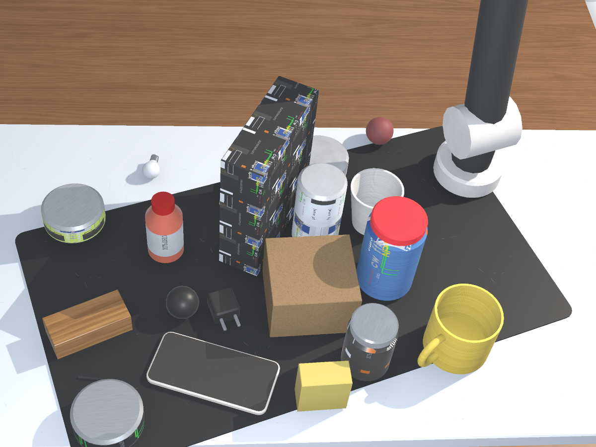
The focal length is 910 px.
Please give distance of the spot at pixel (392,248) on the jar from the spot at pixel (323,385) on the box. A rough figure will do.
Approximately 0.19 m.

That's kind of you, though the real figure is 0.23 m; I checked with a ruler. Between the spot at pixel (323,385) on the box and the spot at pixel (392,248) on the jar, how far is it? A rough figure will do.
0.23 m.

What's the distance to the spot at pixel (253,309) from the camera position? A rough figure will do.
Approximately 1.43 m.

